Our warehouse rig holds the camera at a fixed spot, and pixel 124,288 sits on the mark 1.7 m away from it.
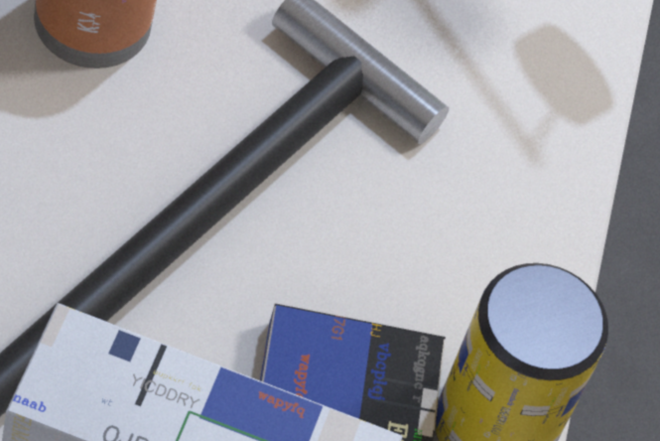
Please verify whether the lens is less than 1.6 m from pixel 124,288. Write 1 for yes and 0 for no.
0
